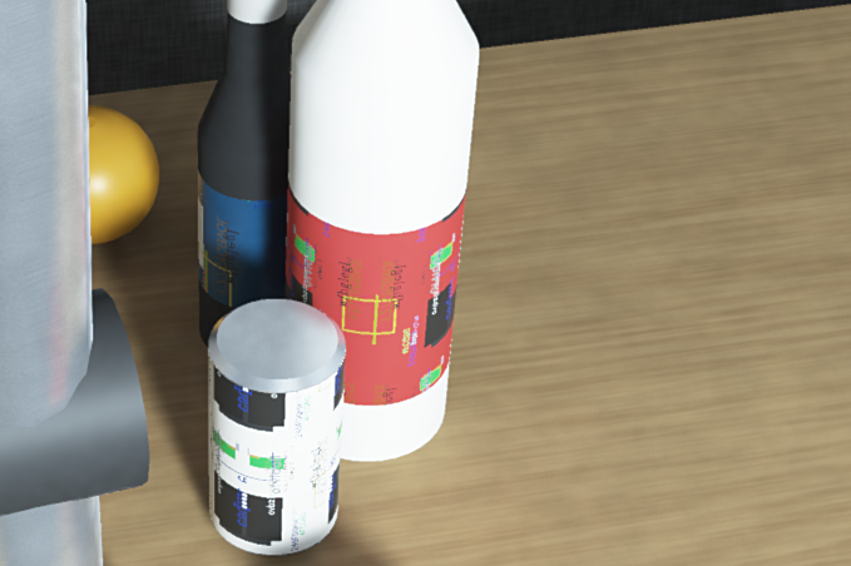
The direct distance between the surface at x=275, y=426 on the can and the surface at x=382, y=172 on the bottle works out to 131 millimetres.
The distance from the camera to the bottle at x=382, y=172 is 1054 millimetres.
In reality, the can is 64 millimetres wide.
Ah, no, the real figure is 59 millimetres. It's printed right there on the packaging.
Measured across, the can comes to 59 millimetres.
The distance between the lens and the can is 986 millimetres.
